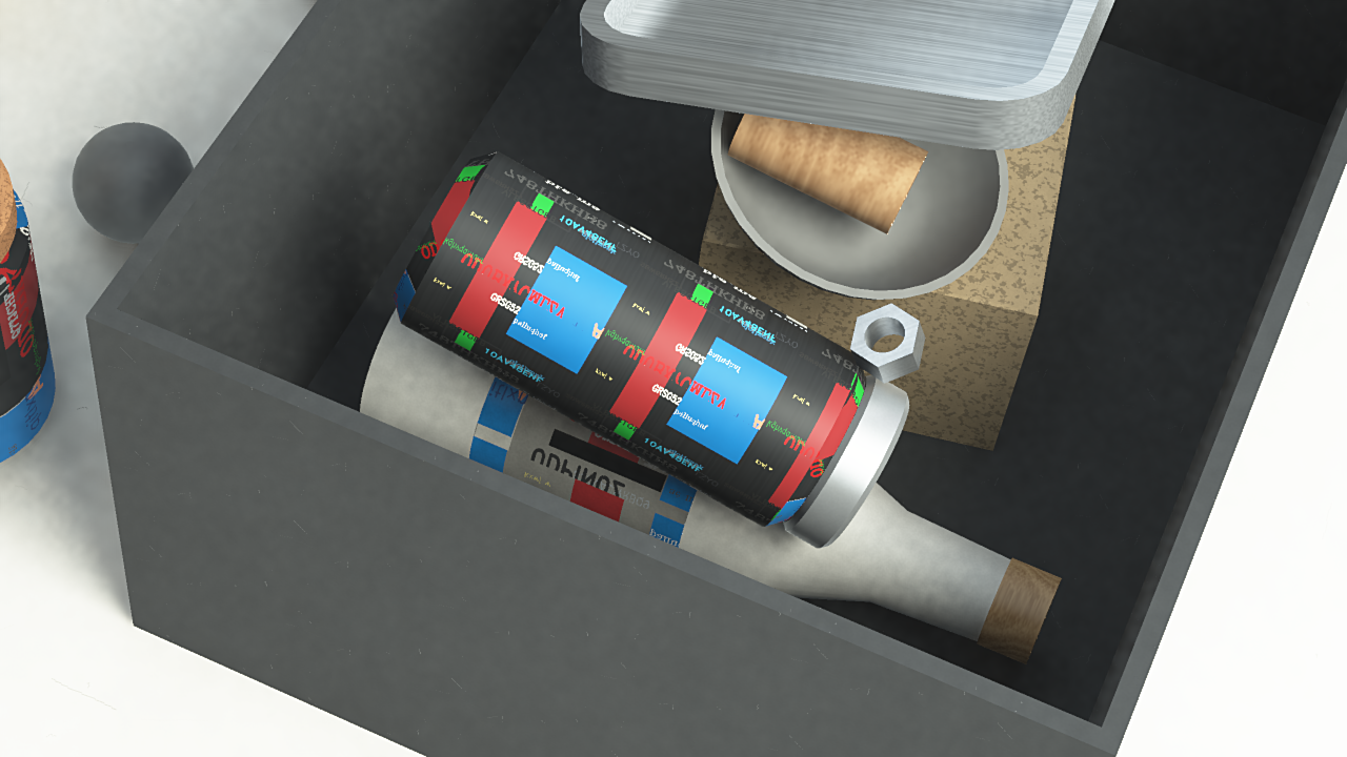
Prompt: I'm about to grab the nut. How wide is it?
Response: around 2.2cm

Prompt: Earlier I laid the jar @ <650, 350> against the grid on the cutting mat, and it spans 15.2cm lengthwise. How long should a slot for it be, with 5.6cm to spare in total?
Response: 20.8cm

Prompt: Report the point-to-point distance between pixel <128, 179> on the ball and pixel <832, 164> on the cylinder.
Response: around 25.3cm

